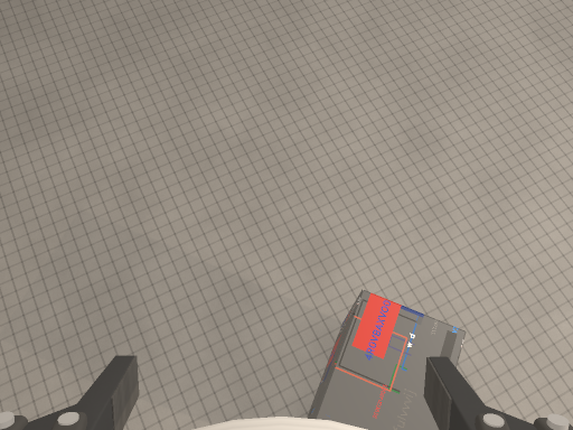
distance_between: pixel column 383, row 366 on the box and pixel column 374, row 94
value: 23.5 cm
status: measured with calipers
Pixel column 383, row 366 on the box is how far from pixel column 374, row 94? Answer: 23.5 cm
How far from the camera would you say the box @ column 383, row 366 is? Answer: 24.3 cm
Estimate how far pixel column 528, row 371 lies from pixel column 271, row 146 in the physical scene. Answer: 23 cm
